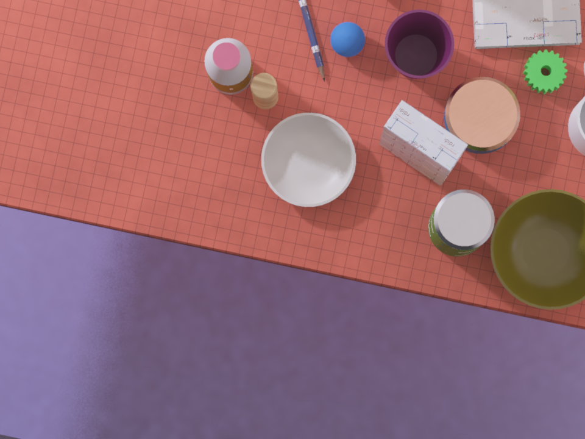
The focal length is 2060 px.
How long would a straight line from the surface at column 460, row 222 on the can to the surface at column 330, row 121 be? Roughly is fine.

~0.2 m

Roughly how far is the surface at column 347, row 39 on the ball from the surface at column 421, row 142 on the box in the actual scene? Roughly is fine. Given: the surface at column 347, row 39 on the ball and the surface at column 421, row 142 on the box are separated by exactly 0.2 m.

0.2 m

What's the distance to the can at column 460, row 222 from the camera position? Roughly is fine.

~2.2 m

